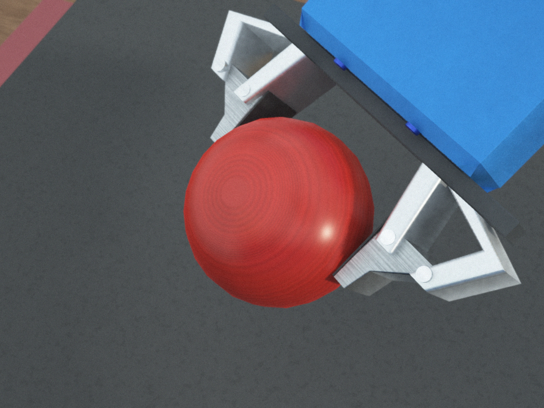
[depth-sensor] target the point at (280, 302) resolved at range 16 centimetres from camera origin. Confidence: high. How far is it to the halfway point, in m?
0.08 m
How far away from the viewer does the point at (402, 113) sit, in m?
0.156 m
